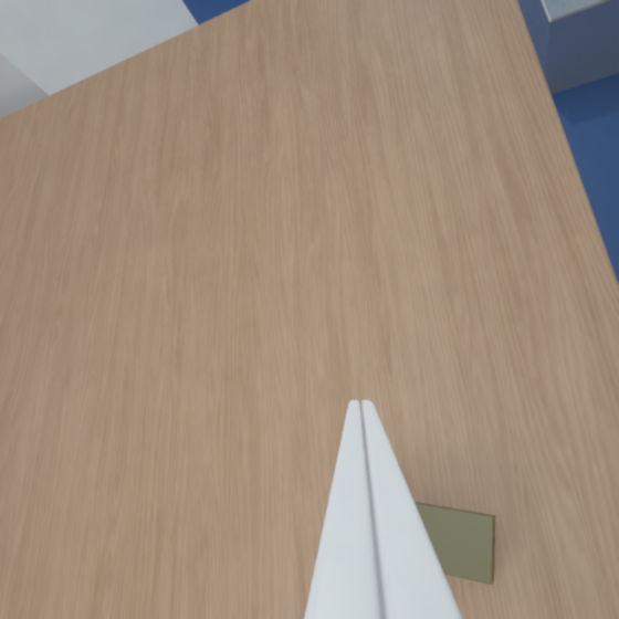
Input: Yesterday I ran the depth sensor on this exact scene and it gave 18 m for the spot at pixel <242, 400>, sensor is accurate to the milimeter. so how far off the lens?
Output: That 18 m doesn't fit this picture. I'd estimate 18.1 in.
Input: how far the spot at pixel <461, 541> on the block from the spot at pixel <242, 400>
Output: About 9 in
